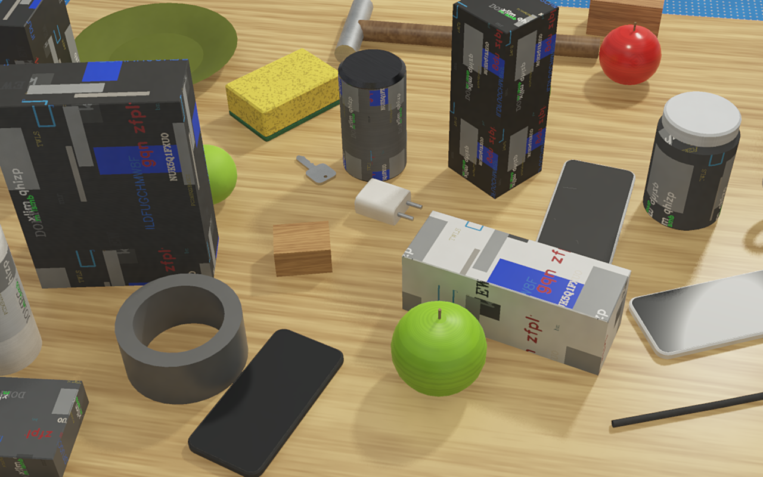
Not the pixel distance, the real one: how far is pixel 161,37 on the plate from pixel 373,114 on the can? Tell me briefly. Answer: Straight-line distance, pixel 161,37 on the plate to pixel 373,114 on the can: 391 mm.
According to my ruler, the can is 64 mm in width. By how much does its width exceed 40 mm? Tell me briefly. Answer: That would be 24 mm.
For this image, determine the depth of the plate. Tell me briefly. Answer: The range from the camera to the plate is 1274 mm.
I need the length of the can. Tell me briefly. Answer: The longest visible dimension of the can is 128 mm.
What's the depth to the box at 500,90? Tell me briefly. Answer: Seen from the camera, the box at 500,90 lies at a depth of 961 mm.
